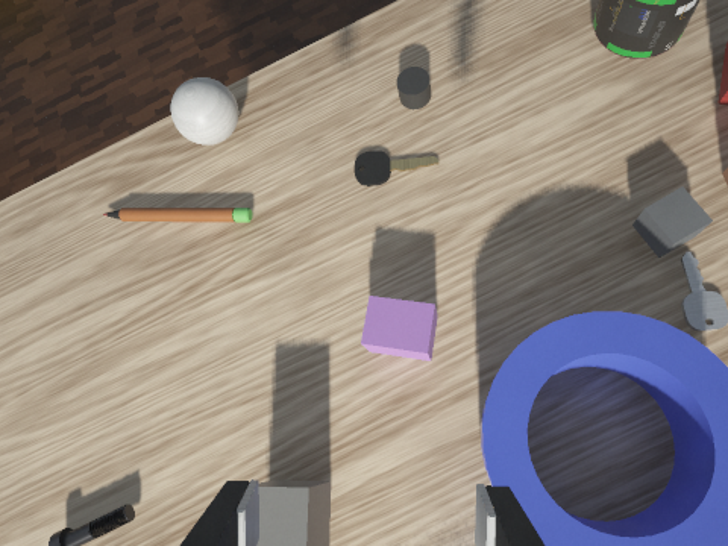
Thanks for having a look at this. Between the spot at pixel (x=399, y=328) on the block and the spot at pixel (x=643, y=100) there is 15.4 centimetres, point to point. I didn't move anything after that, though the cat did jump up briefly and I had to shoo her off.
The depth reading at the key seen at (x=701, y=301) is 21.5 centimetres.
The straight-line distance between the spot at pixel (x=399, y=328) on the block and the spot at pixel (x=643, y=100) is 15.4 centimetres.
